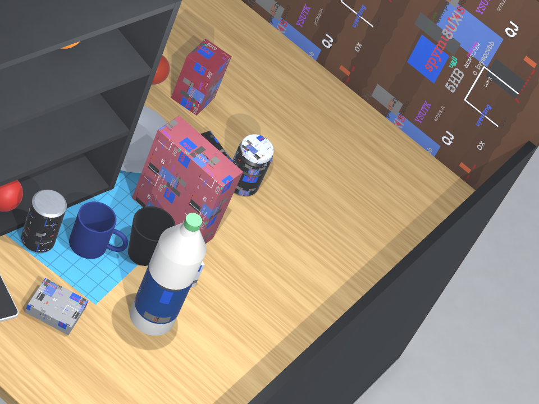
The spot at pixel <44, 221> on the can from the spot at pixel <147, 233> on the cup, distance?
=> 24 centimeters.
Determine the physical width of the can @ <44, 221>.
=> 7 centimeters.
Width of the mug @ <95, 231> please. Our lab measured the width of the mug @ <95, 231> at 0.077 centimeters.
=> 0.077 centimeters can't be right. It looks like about 10 centimeters.
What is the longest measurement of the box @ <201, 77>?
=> 15 centimeters.
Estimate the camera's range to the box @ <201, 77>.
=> 343 centimeters.
